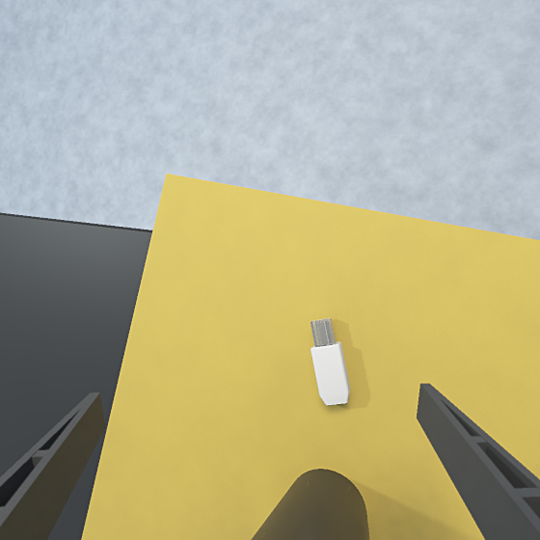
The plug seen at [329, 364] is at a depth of 8.4 inches.
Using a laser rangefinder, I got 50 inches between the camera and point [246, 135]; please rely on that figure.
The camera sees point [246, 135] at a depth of 50 inches.
